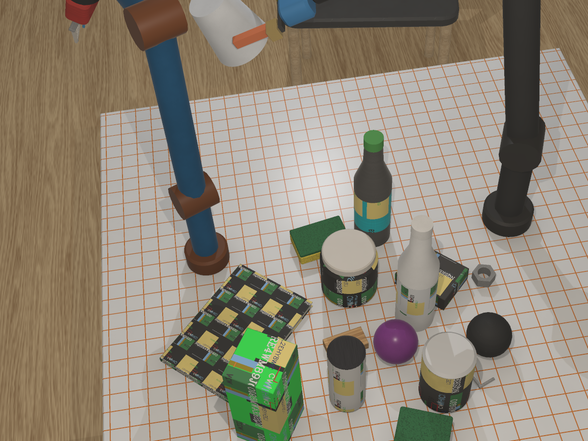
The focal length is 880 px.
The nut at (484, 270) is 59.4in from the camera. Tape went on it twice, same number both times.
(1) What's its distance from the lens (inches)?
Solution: Depth: 59.4in.
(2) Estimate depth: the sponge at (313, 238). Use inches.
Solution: The camera is 61in from the sponge at (313, 238).
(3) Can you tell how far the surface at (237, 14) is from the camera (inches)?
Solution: The depth is 53.6in.
